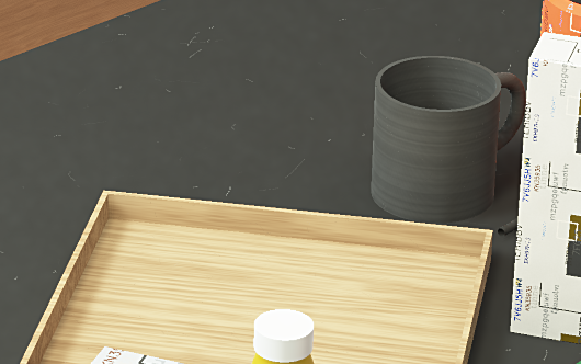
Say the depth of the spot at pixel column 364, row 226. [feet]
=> Its depth is about 5.9ft.
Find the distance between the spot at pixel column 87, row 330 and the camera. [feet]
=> About 5.6ft.
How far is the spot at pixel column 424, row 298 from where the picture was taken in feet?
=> Roughly 5.7ft.
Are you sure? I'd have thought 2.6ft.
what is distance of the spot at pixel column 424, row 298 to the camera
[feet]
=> Roughly 5.7ft.
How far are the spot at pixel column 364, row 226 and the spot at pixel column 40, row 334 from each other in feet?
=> Just about 0.8ft.
